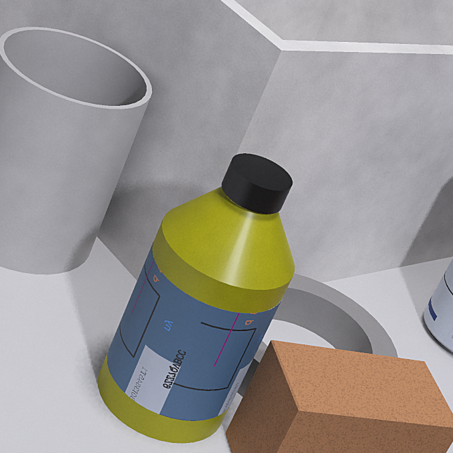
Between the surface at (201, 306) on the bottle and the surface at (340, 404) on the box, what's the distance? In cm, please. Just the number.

7.9

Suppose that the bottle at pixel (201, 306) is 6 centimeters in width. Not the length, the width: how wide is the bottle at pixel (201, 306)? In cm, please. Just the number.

6

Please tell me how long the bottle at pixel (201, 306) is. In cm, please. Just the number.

13.6

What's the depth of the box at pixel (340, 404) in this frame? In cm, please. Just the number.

50

